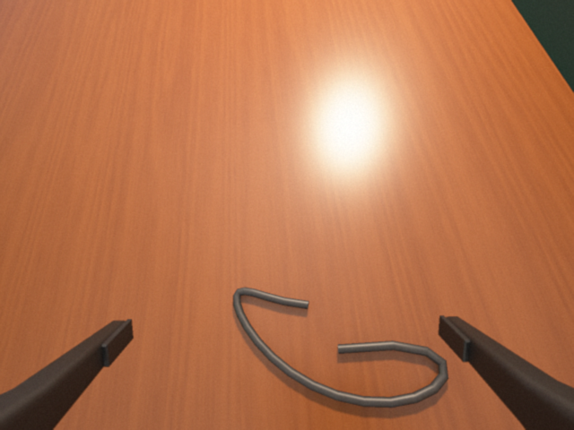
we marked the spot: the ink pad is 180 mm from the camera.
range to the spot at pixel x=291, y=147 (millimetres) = 292
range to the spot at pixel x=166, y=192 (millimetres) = 287
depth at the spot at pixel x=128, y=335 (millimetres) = 107
